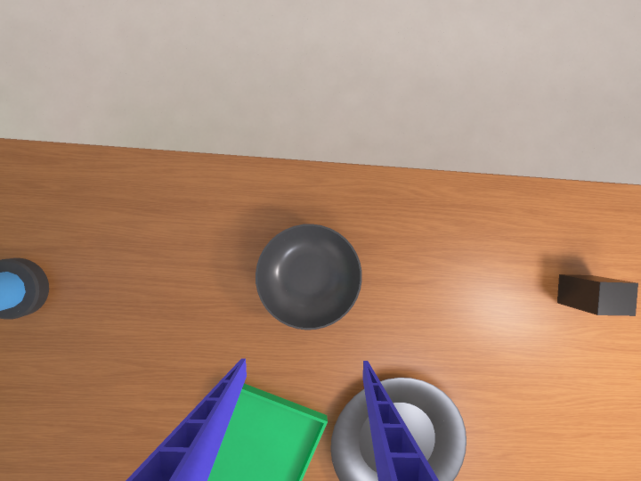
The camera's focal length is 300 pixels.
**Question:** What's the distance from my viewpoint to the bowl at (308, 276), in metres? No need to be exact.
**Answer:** The depth is 0.47 m.

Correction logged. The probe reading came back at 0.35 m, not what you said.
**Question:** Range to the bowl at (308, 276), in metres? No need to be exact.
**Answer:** I'll go with the given 0.35 m.

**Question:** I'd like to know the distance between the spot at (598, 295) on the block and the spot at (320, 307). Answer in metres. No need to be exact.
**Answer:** I get 0.3 m.

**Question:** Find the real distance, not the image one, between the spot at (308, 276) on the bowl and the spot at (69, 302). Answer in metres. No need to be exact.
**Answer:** 0.27 m

